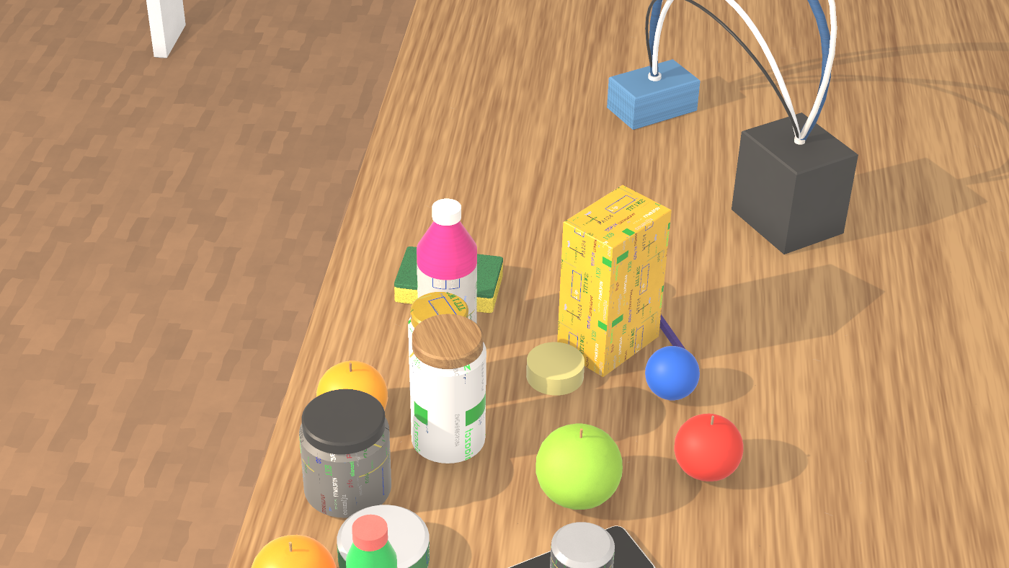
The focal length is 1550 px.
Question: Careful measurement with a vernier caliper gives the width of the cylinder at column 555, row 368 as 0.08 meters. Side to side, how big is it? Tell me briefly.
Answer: Based on your figure, 0.08 meters.

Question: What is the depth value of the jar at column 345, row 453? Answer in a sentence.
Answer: That's 1.91 meters.

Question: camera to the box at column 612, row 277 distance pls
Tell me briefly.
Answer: Depth: 2.11 meters.

